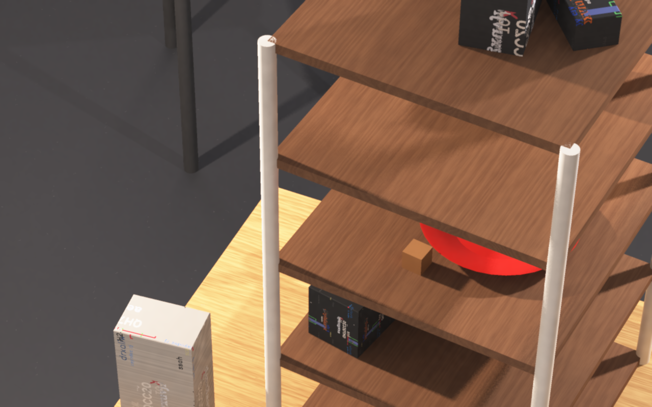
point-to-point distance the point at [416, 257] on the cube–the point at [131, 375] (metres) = 0.39
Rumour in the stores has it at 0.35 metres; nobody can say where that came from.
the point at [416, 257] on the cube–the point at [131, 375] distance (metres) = 0.39
